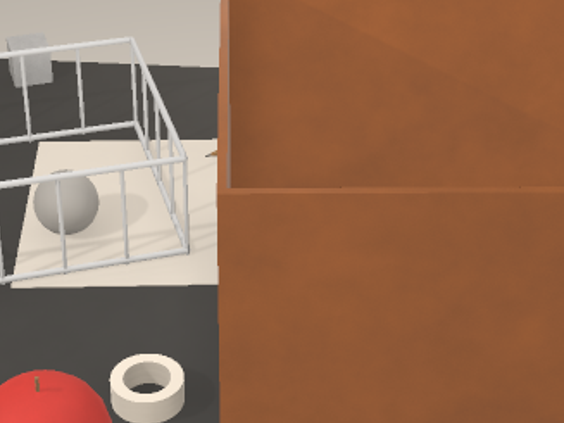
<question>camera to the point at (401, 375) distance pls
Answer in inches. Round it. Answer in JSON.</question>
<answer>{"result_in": 31}</answer>
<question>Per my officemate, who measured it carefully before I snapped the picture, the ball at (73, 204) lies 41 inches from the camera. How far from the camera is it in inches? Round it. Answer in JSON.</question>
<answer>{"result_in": 41}</answer>
